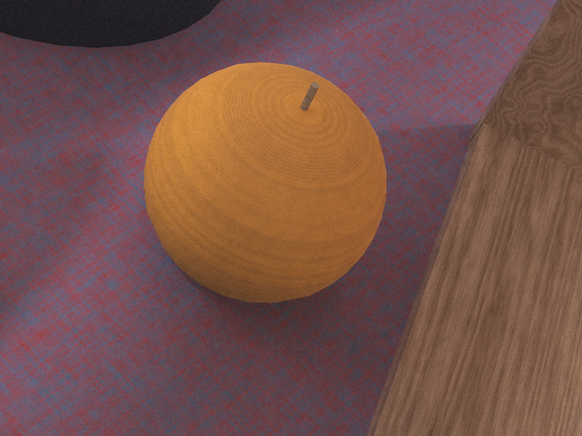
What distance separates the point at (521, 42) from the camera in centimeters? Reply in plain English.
The camera is 59.8 centimetres from the point at (521, 42).
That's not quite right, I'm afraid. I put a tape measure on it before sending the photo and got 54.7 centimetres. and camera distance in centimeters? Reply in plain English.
It's 54.7 centimetres away.
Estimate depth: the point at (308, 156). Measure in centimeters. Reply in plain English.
It's 36.9 centimetres away.
